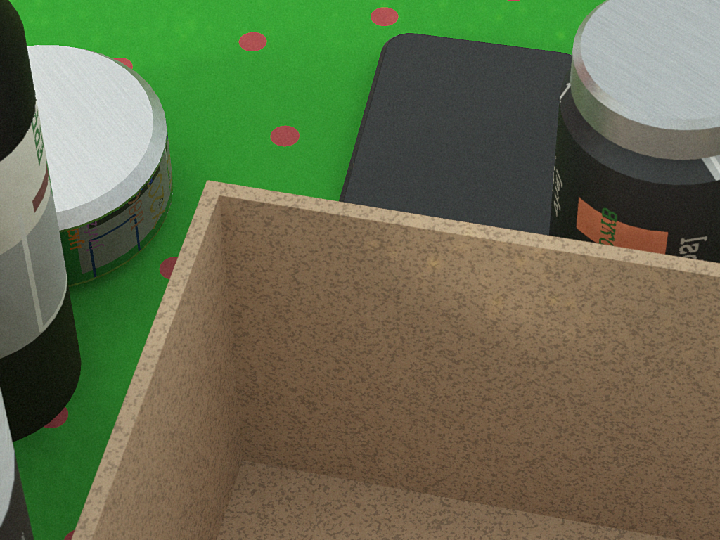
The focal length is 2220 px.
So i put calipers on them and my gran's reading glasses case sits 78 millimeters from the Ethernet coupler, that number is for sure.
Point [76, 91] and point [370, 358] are 167 millimeters apart.
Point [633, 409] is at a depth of 604 millimeters.
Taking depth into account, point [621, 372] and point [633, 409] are 16 millimeters apart.
